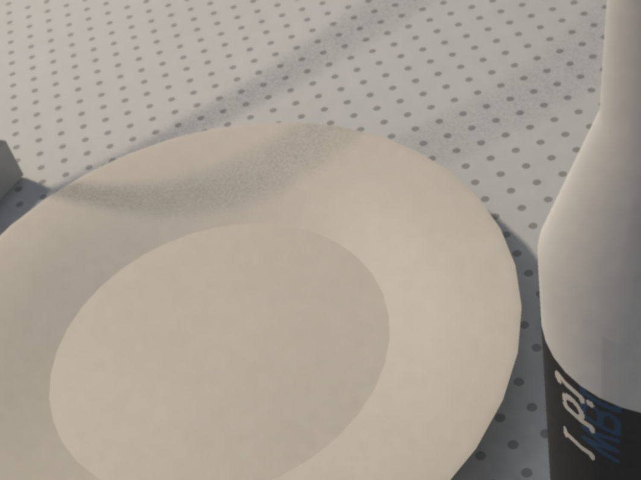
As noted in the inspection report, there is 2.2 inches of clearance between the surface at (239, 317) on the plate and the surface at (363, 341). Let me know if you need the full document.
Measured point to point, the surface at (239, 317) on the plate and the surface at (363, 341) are 2.2 inches apart.
